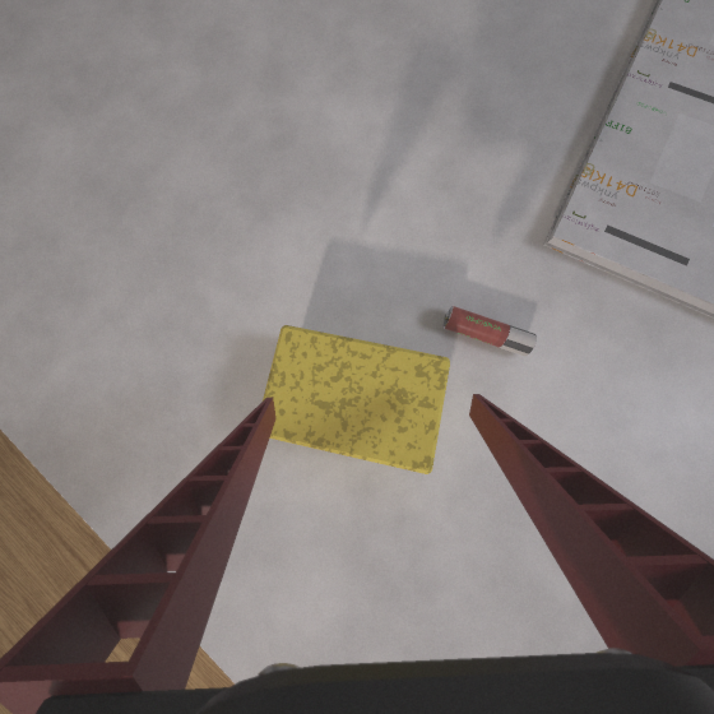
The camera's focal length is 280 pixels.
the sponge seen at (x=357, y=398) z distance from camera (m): 0.138
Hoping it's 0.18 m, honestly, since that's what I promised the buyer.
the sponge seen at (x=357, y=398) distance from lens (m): 0.138
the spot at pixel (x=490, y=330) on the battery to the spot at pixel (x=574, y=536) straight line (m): 0.117
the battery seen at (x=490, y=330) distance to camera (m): 0.162
